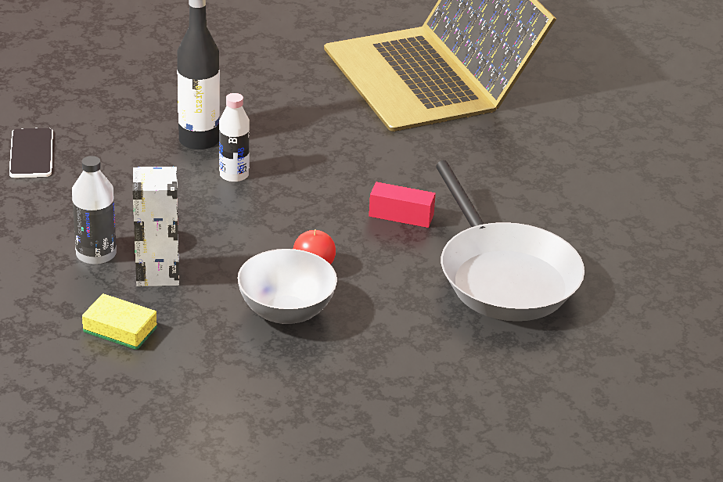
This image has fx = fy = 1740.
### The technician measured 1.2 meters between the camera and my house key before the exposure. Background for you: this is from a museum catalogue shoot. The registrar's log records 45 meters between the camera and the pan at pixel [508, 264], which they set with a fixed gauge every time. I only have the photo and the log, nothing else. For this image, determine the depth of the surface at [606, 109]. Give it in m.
3.41 meters

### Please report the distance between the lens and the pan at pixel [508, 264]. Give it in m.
That 45 meters doesn't fit this picture. I'd estimate 2.98 meters.

